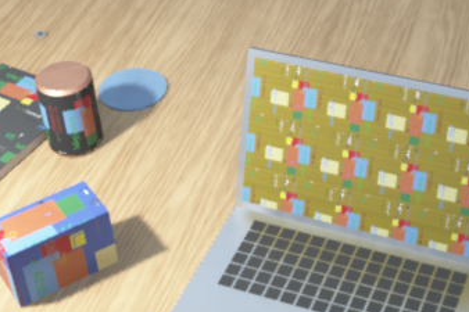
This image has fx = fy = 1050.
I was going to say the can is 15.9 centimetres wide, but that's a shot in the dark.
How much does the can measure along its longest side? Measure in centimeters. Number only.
12.6
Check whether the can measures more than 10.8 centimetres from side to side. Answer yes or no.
no
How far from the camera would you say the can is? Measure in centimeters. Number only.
135.1
